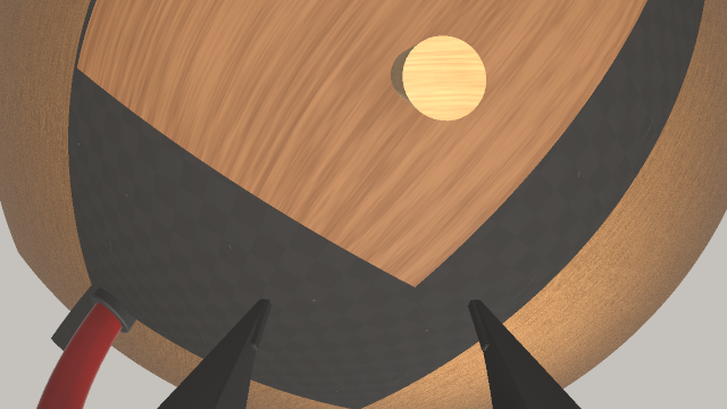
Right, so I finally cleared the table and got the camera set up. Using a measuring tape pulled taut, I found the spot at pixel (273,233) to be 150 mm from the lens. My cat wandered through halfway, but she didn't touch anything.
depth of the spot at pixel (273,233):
150 mm
